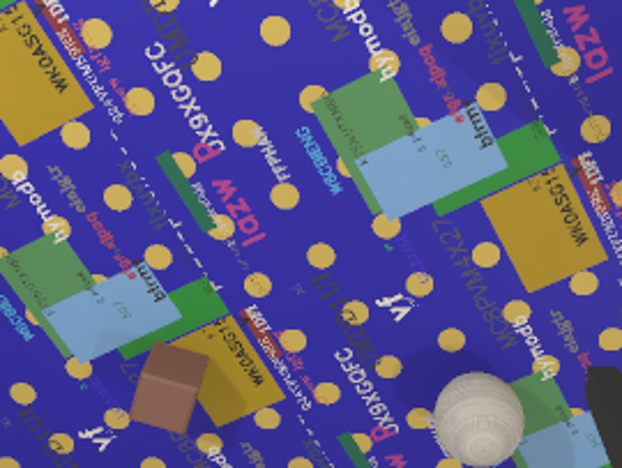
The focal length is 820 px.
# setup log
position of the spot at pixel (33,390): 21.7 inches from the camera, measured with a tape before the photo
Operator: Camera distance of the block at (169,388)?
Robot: 19.6 inches
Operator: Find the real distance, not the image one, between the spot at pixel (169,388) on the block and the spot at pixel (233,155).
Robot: 5.6 inches
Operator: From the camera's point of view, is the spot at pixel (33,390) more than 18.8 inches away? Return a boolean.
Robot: True
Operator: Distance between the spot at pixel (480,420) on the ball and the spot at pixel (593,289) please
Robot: 4 inches
